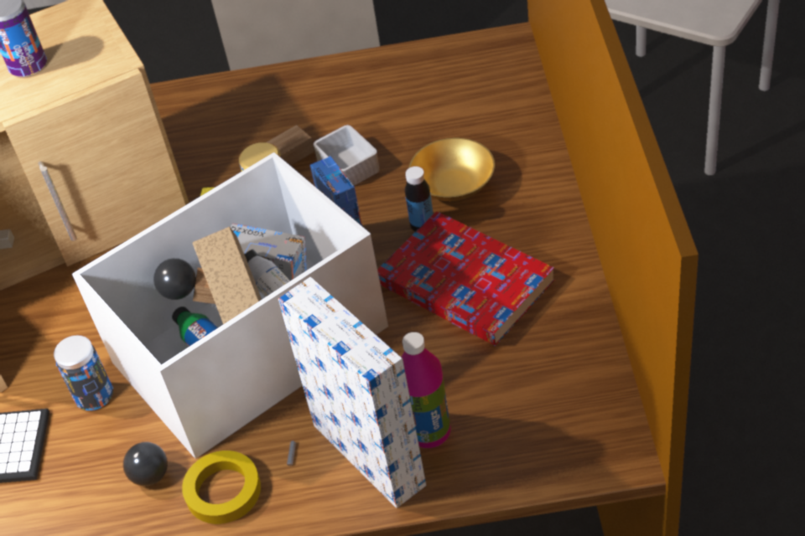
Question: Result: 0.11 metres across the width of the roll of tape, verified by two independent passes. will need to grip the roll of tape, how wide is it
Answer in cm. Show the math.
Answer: True size = 11.0 cm (given)
No estimate is needed, so the answer is 11.0 cm.
